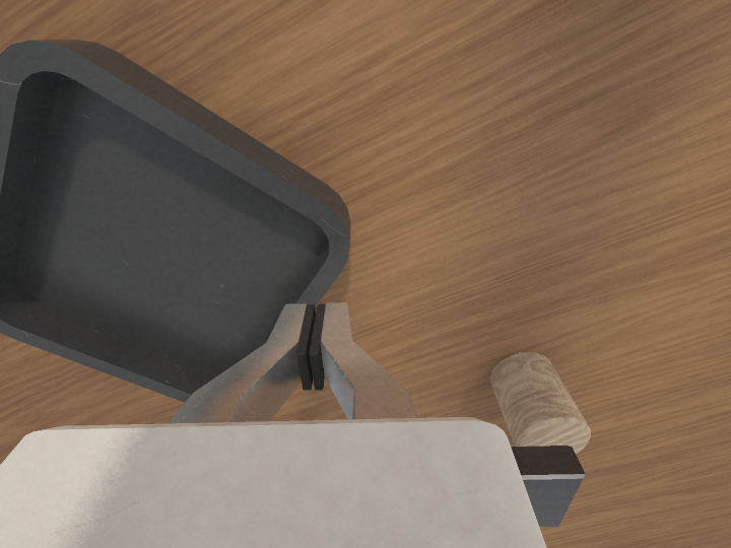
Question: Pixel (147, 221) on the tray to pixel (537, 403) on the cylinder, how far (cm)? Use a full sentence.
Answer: From pixel (147, 221) on the tray to pixel (537, 403) on the cylinder it is 17.5 cm.

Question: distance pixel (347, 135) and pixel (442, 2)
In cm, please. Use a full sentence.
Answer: From pixel (347, 135) to pixel (442, 2) it is 4.7 cm.

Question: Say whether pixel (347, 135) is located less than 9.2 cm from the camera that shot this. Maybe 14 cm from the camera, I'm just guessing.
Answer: No.

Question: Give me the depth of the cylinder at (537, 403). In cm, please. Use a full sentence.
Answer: The z-distance from the camera to the cylinder at (537, 403) is 16 cm.

